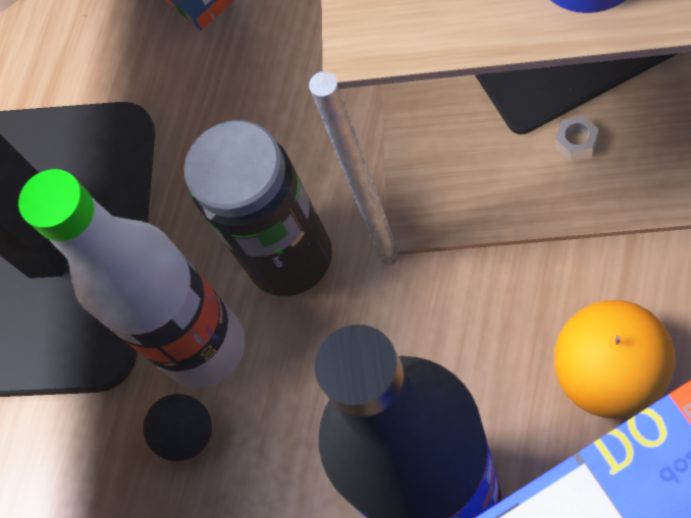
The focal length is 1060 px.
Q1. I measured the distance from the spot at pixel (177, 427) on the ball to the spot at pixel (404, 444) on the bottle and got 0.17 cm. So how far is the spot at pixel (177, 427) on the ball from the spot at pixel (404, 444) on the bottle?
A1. That 0.17 cm doesn't fit this picture. I'd estimate 26.2 cm.

